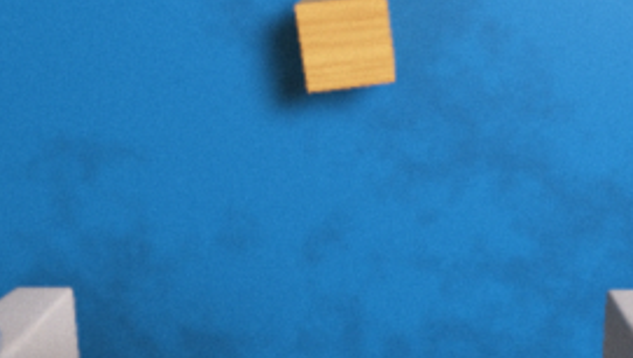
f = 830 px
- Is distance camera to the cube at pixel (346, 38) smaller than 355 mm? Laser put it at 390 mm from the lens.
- No
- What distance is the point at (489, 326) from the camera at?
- 475 mm
